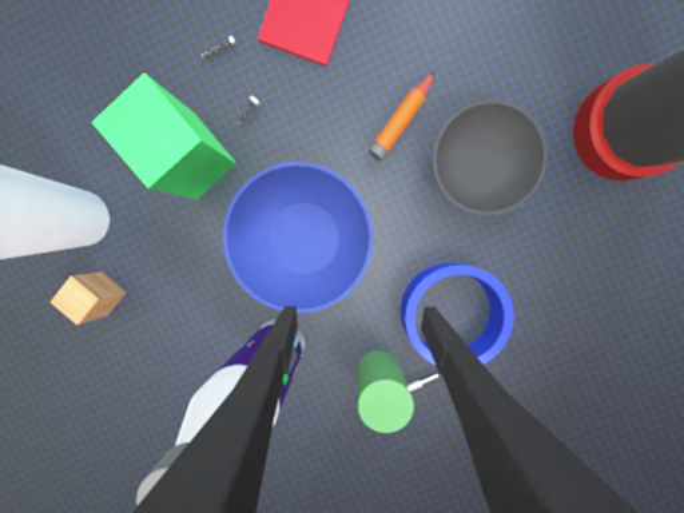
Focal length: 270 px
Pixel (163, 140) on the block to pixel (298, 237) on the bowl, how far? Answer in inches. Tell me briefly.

Looks like 4.8 inches.

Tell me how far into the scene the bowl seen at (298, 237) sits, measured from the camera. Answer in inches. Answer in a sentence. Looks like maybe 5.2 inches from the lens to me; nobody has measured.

It's roughly 9.8 inches from the lens.

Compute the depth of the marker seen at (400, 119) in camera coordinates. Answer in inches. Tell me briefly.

Close to 9 inches.

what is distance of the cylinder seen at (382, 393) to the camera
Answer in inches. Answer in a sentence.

The depth is 8.1 inches.

